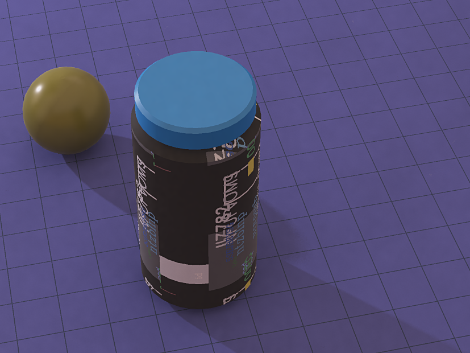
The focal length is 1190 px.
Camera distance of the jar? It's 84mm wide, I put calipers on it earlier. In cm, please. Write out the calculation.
True span ≈ 8.4 cm (as stated)
Opposite edges: (134, 180), (258, 180)
Apparent span = 258 − 134 = 124 px
Depth = focal length × true span ÷ apparent span = 1190 × 8.4 ÷ 124 = 80.6 cm
